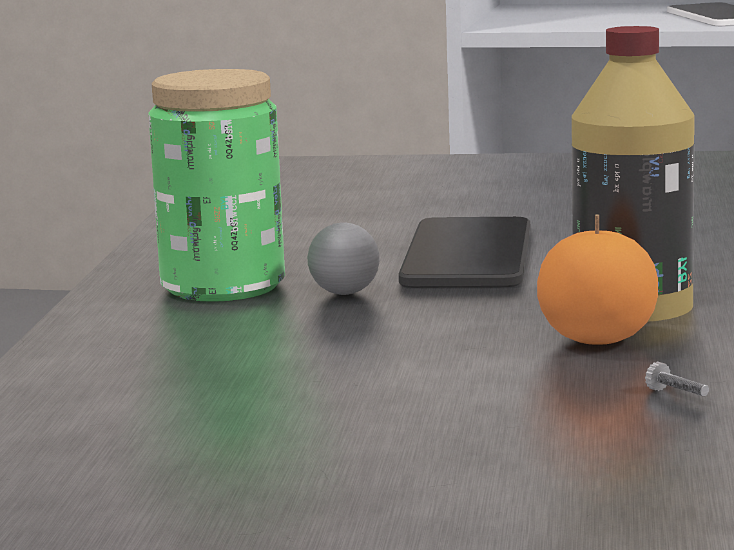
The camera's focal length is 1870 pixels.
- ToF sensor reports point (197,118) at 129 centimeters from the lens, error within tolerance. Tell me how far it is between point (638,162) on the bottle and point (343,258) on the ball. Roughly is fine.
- ~22 centimeters
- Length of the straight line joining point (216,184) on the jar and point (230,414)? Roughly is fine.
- ~26 centimeters
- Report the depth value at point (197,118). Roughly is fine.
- 129 centimeters
